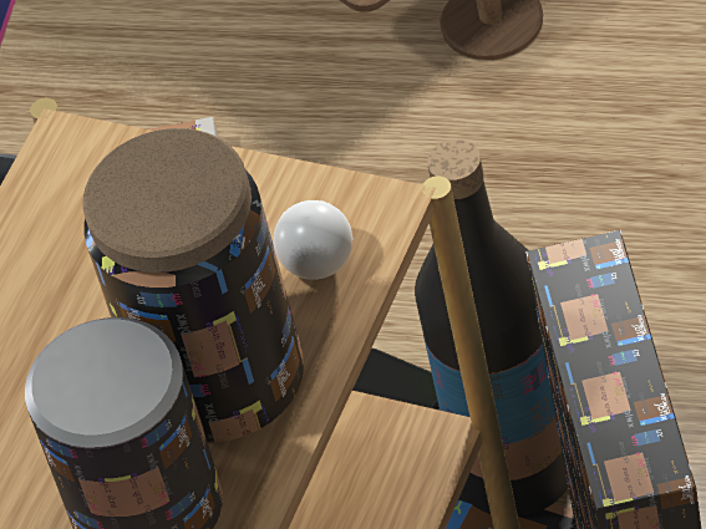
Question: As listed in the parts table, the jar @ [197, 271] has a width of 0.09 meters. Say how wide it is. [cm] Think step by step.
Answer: True size = 9.0 cm (given)
Answer: 9.0 cm
